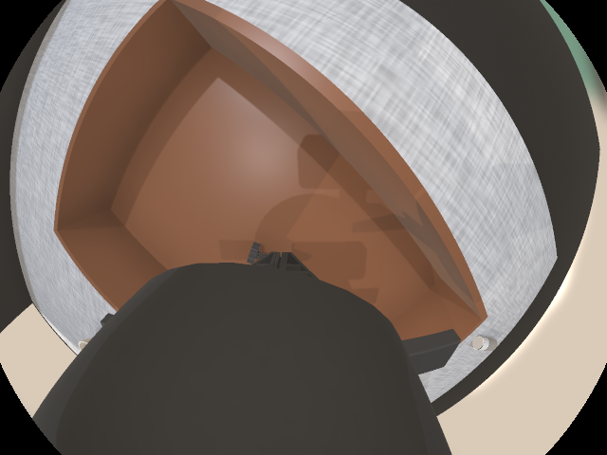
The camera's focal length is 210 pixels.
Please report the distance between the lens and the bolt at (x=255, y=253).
0.123 metres or so.
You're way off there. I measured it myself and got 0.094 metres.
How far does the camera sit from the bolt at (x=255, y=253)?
According to the information above, 0.094 metres.
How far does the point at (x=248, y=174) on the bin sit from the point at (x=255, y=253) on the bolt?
I get 0.037 metres.
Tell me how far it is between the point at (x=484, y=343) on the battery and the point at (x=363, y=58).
It comes to 0.274 metres.
